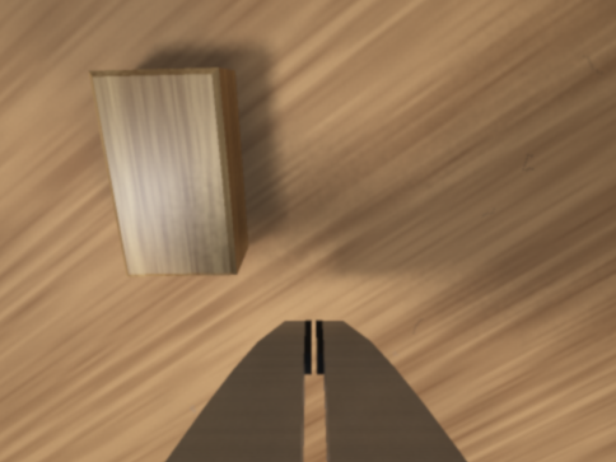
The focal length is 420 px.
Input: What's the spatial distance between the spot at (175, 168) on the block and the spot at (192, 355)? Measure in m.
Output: 0.075
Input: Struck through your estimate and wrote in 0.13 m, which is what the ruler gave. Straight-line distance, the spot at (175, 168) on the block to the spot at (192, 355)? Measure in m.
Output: 0.13
